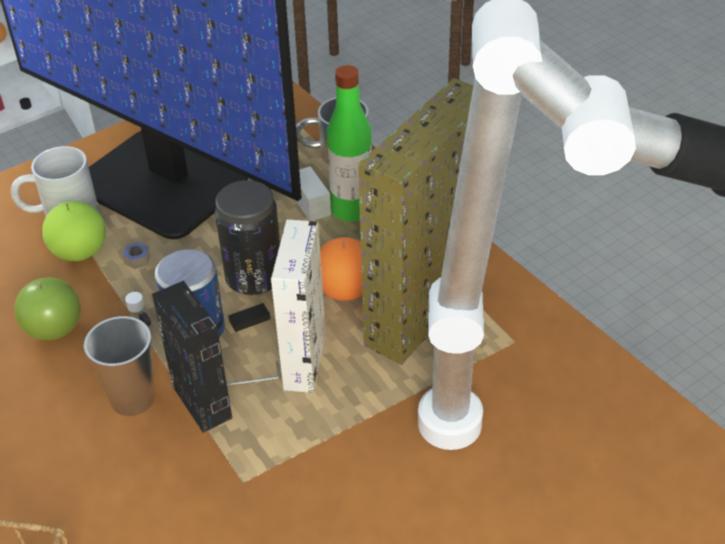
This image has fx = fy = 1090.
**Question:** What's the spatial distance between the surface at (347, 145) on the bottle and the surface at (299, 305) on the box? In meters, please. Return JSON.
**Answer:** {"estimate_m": 0.31}

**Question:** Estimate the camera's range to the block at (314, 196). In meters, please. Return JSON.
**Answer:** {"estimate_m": 1.52}

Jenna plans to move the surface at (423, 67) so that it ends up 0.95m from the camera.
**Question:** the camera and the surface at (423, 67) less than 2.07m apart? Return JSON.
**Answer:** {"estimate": false}

